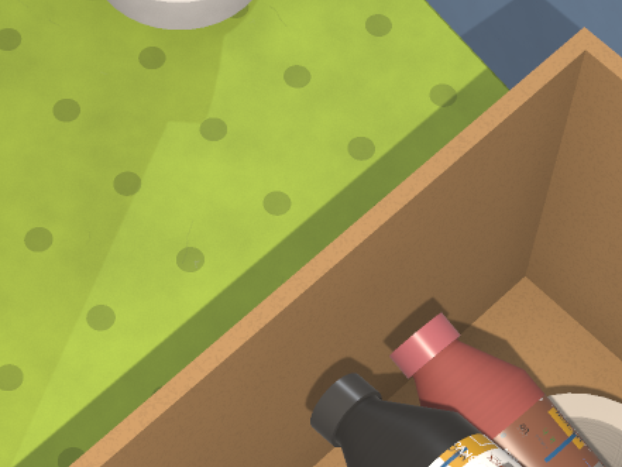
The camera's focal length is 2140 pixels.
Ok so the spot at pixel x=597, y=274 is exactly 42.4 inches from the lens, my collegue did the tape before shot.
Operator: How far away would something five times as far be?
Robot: 212 inches
